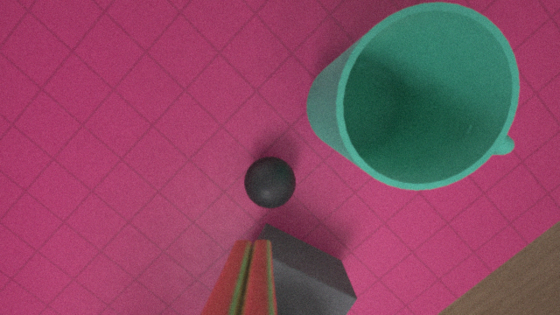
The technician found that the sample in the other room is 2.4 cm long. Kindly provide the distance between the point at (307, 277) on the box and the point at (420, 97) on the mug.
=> roughly 15.6 cm
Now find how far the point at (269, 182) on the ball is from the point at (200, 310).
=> 17 cm
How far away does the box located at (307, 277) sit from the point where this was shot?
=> 19.1 cm.
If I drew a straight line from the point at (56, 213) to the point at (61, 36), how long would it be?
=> Around 15.8 cm.
